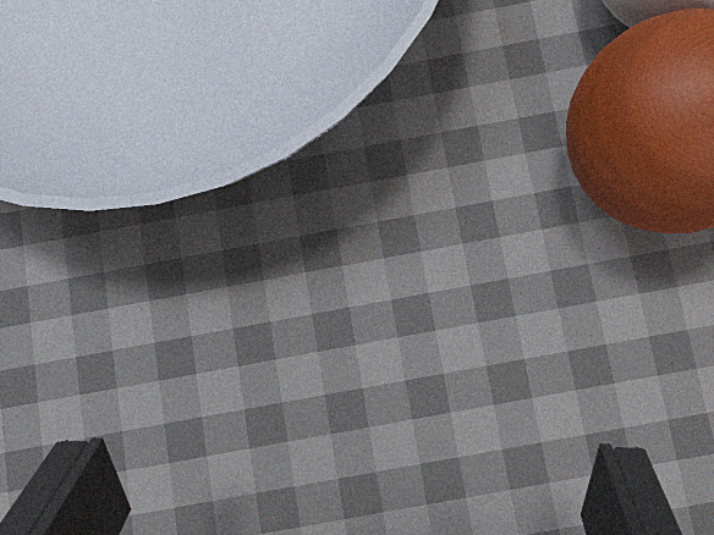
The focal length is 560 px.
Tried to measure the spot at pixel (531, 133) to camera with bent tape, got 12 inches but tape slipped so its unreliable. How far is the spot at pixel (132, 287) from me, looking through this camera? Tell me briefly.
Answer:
Approximately 7.3 inches.
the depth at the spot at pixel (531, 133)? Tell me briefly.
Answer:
Estimated at 6.8 inches.
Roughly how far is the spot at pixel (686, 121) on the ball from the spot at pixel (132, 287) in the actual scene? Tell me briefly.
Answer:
Roughly 6.4 inches in a straight line.
